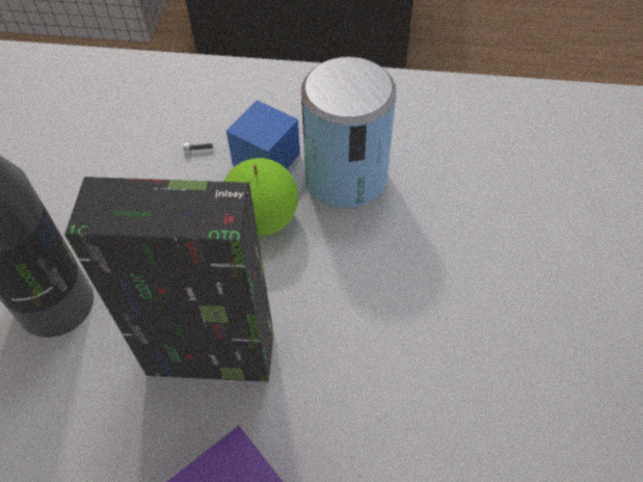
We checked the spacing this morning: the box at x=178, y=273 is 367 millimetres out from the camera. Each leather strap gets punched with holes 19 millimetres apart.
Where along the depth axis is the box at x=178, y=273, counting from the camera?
367 millimetres
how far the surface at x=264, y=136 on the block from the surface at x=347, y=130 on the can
100 millimetres
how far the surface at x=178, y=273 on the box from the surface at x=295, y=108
324 millimetres
